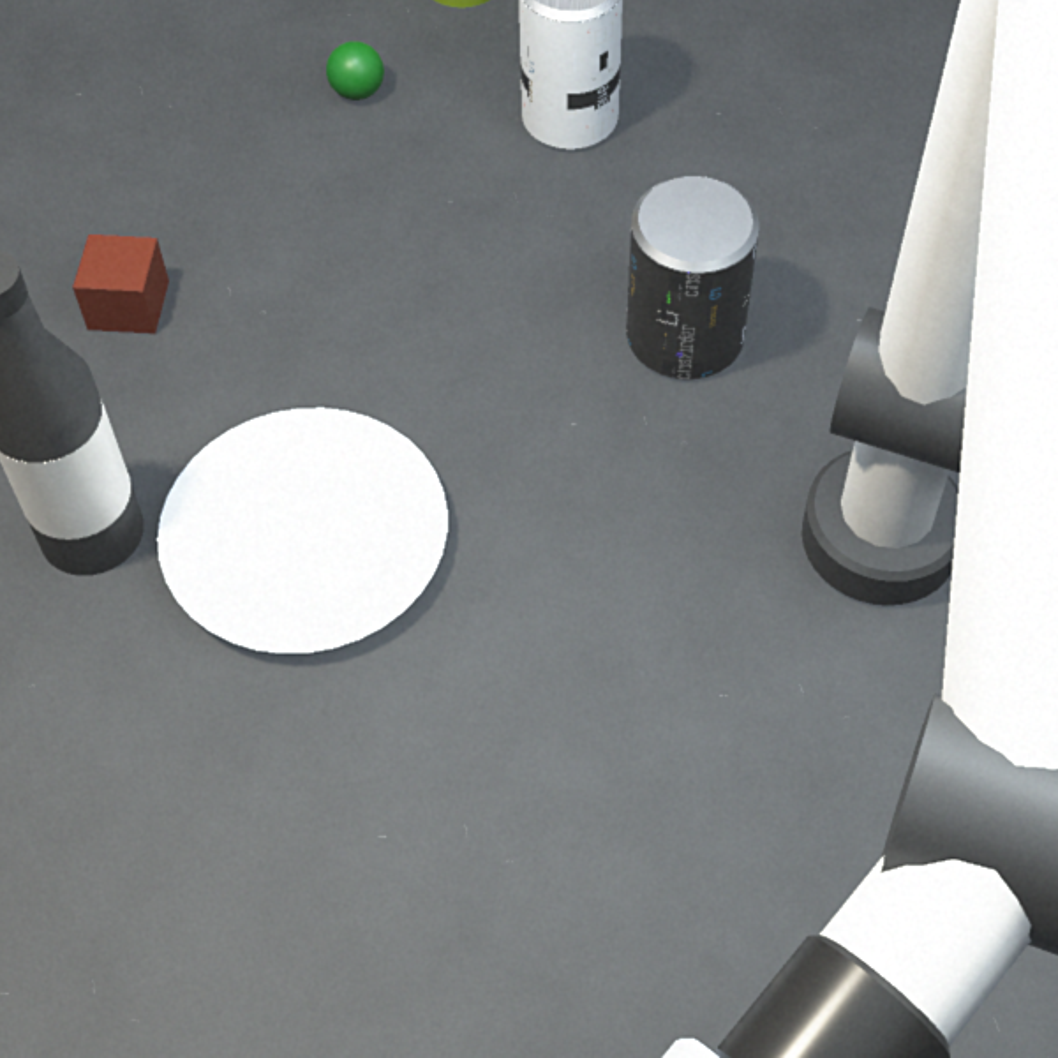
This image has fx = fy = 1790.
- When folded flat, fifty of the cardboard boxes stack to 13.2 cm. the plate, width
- around 16.3 cm
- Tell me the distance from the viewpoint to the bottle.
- around 90.6 cm
